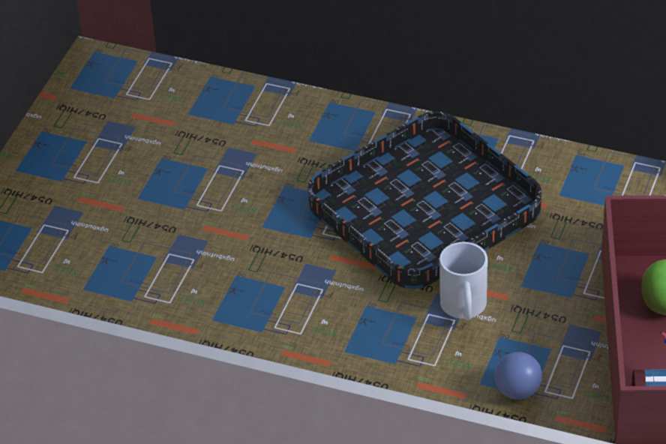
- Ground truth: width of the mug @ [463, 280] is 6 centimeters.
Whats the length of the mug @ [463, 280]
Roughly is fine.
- Along its longest axis, the mug @ [463, 280] measures 10 centimeters.
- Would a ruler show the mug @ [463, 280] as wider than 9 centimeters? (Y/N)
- N
